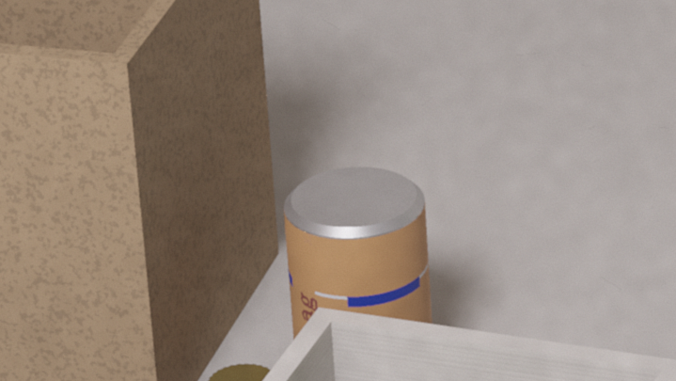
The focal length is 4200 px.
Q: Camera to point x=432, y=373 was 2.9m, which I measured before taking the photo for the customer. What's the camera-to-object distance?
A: 2.9m
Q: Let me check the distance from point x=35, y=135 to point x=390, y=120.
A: 0.56m
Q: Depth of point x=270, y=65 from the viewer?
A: 3.49m
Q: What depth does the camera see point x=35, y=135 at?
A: 2.89m
